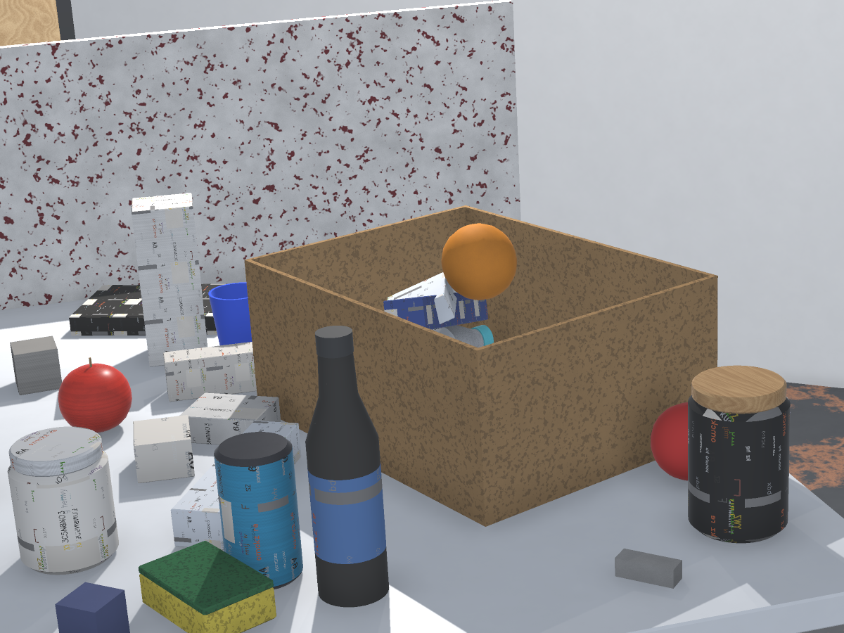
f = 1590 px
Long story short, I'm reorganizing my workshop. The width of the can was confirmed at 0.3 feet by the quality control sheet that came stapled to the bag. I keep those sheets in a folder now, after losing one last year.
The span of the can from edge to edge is 0.3 feet.
